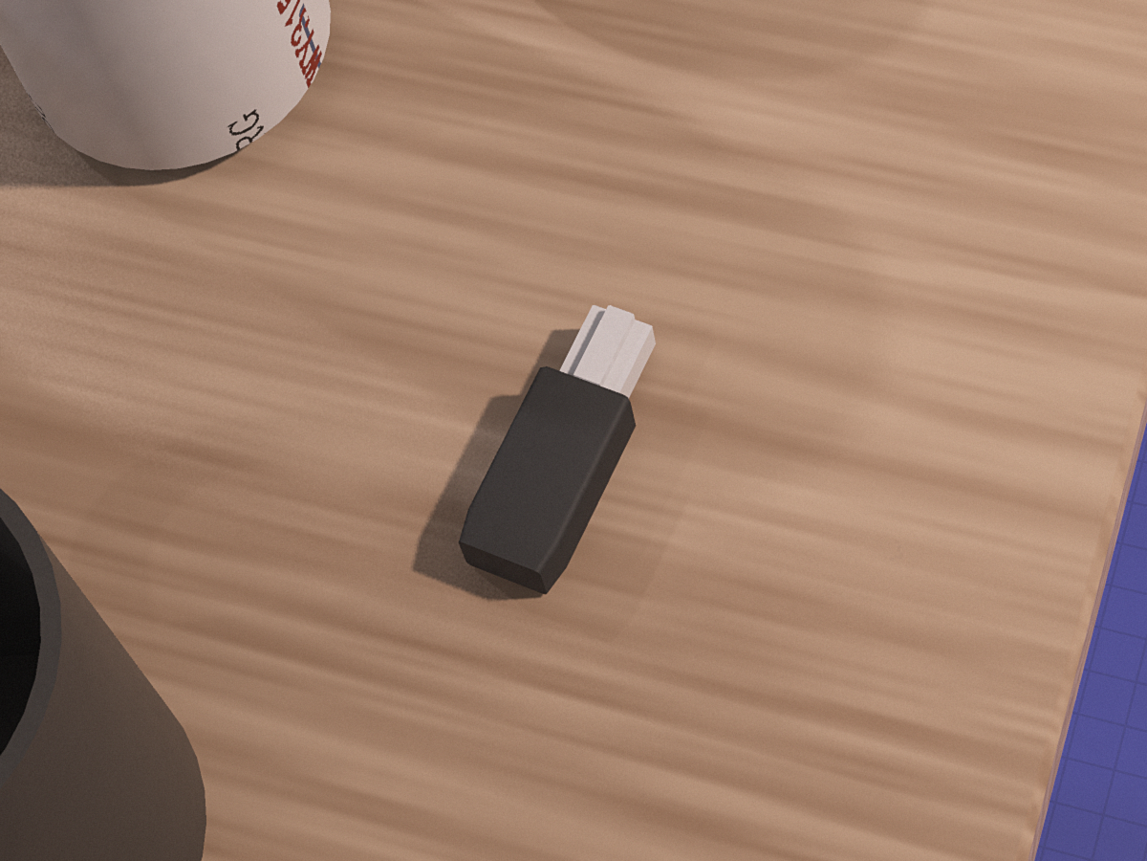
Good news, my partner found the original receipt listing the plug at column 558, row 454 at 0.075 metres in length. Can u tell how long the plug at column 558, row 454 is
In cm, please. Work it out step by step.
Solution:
Physical span = 7.5 cm (from the question)
Answer: 7.5 cm
